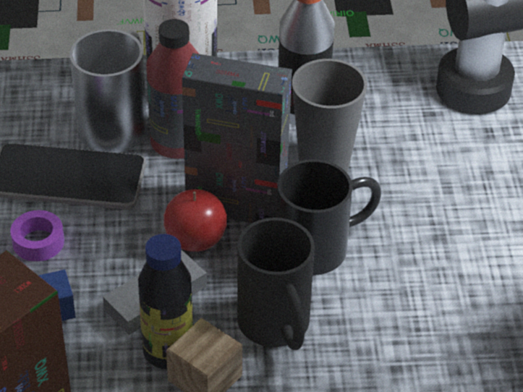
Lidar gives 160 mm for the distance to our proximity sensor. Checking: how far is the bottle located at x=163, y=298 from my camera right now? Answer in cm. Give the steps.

Physical size ~ 4.5 cm
Endpoints: (138, 302), (191, 300)
Size in pixels = sqrt((191 - 138)**2 + (302 - 300)**2) = 53 px
Focal length ~ 1400 px
Depth = focal length * physical size / size in pixels = 1400 * 4.5 / 53 = 118.9 cm
